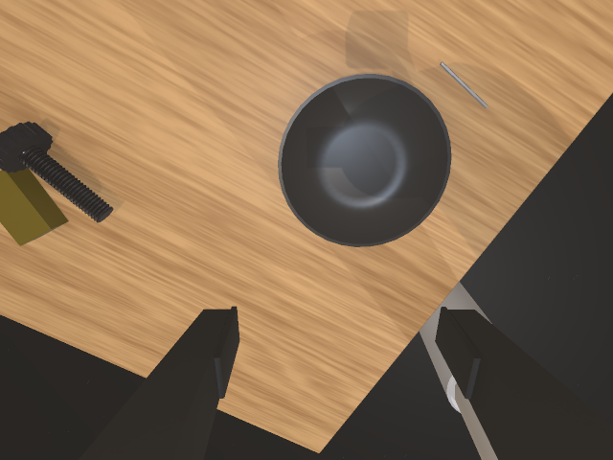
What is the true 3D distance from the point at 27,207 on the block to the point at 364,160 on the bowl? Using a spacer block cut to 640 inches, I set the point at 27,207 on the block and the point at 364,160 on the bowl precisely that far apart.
About 12.4 inches, going by the photo. Is 640 inches a typo?
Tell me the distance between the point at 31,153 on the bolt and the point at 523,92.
16.6 inches.
